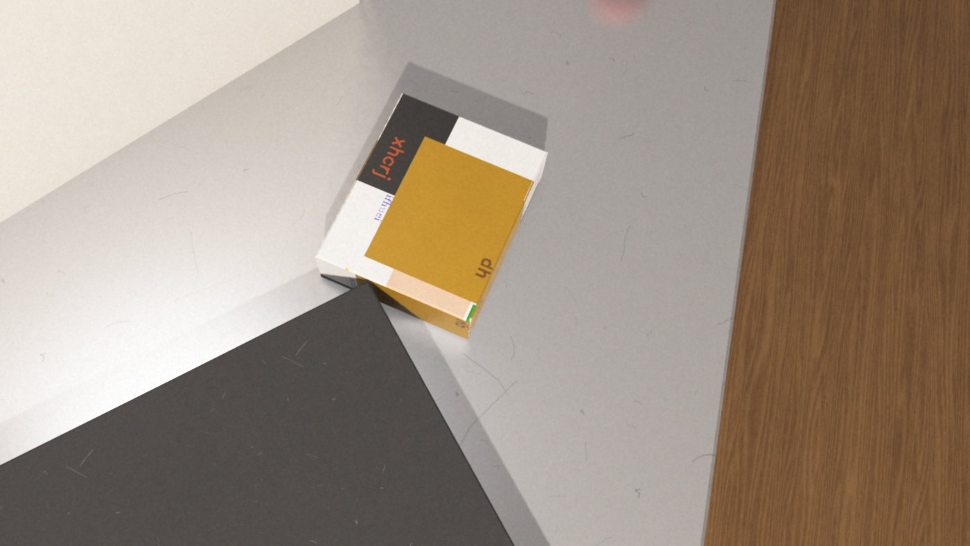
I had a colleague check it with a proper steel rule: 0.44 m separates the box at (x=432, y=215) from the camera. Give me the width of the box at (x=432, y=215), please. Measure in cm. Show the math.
Depth = 44.0 cm (given)
Opposite edges: (356, 179), (509, 248)
Size in the image = sqrt((509 - 356)**2 + (248 - 179)**2) = 168 px
Focal length ~ 980 px
Actual size = depth * size in the image / focal length = 44.0 * 168 / 980 = 7.5 cm
